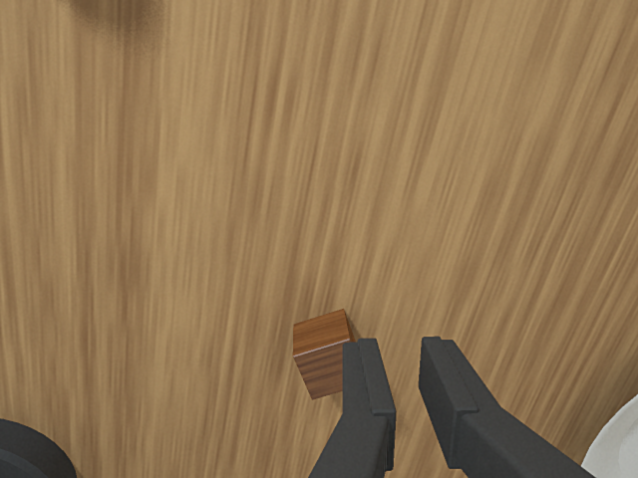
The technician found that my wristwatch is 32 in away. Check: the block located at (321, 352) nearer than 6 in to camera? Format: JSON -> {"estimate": false}
